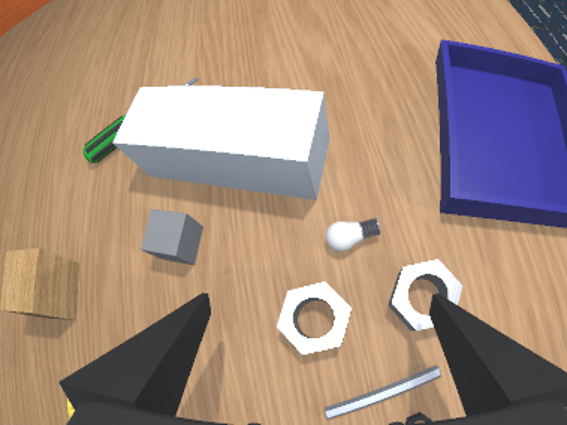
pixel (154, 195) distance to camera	26.2 centimeters
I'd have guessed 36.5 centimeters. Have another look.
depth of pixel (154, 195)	26.2 centimeters
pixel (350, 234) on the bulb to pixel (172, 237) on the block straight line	11.3 centimeters
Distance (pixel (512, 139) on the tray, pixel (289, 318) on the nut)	21.3 centimeters
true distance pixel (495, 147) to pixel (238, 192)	19.9 centimeters
